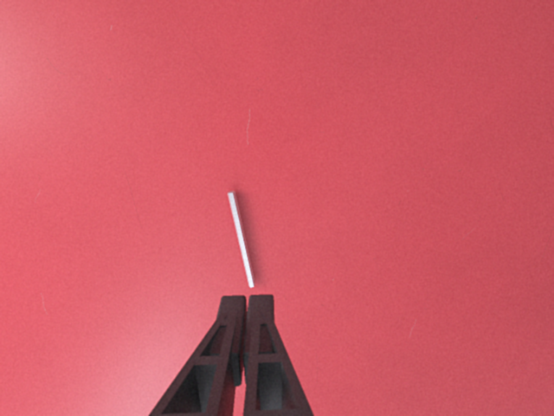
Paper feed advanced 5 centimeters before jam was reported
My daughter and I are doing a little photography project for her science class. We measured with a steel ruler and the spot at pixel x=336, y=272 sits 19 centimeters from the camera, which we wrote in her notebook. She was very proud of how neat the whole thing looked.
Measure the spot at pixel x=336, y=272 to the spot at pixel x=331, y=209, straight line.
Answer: 5 centimeters.
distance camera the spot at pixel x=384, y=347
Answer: 22 centimeters.
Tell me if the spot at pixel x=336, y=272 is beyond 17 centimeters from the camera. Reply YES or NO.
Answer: YES.
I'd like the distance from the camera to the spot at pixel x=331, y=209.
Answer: 17 centimeters.
